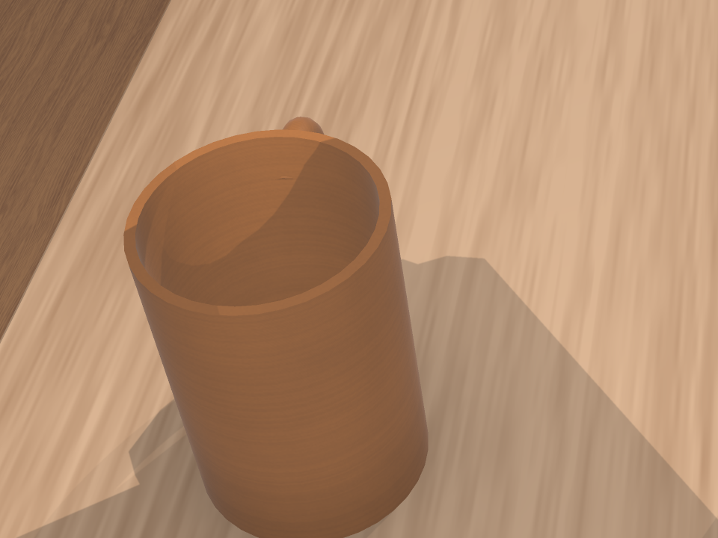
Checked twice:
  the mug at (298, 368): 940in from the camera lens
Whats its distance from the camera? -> It looks closer to 13.9in, so I'd double-check that 940in.
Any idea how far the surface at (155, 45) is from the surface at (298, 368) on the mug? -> 10.6in
